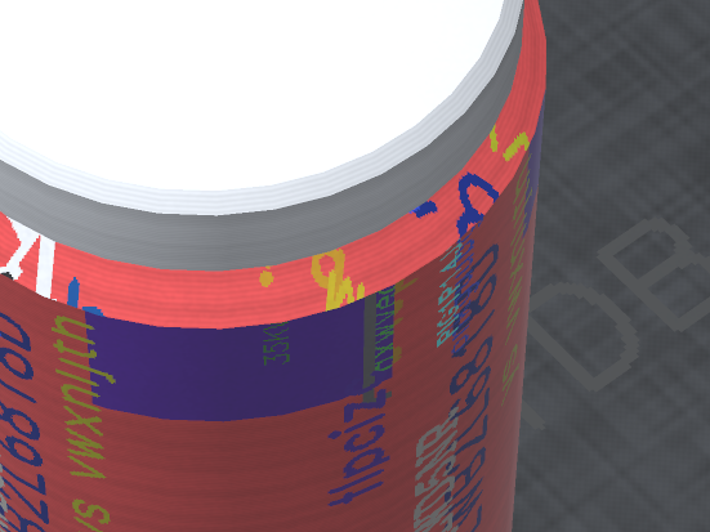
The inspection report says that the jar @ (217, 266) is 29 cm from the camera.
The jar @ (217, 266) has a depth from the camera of 29 cm.
